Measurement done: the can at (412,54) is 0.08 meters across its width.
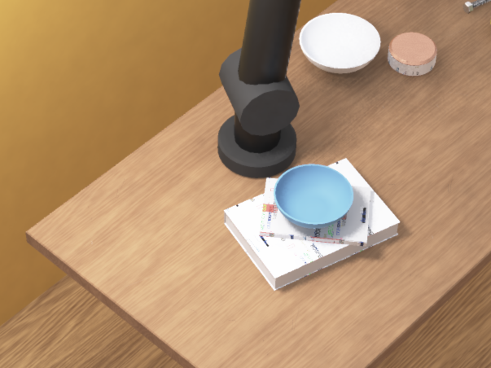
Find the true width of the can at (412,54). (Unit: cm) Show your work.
True size = 8.0 cm, as given
There's nothing to calculate: the width is 8.0 cm.
